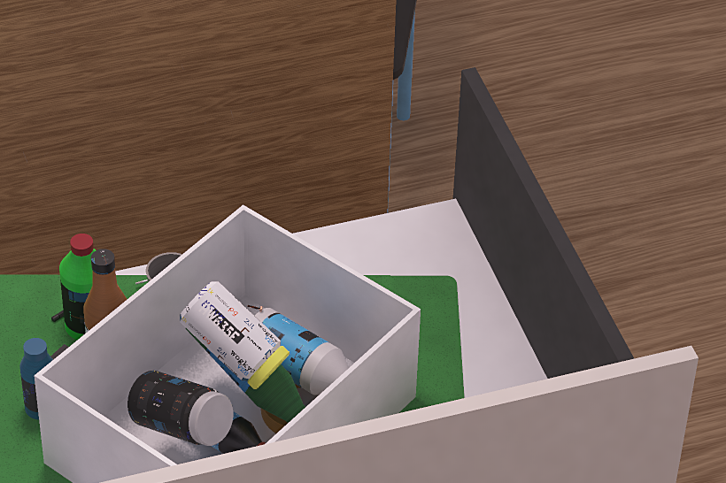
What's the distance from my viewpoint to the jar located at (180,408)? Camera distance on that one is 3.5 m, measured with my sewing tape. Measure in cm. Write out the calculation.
Distance = 350.0 cm (given)
Answer: 350.0 cm
